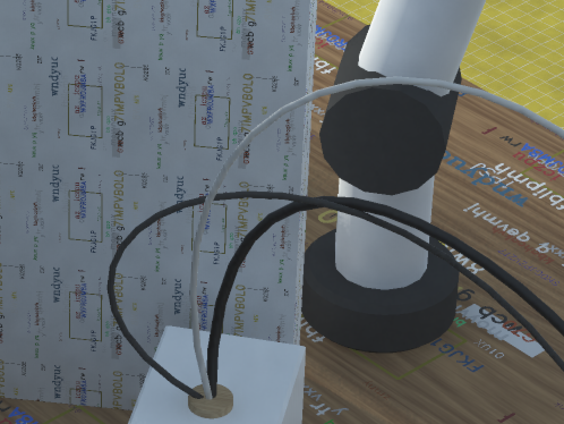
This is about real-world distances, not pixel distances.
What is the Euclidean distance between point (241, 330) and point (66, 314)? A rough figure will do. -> ~0.1 m
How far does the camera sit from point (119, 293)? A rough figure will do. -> ~1.6 m
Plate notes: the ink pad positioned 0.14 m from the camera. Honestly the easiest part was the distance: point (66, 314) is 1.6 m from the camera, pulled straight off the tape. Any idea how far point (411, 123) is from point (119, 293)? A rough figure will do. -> ~0.2 m
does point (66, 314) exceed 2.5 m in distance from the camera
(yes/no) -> no
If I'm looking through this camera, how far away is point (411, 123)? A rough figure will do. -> ~1.6 m
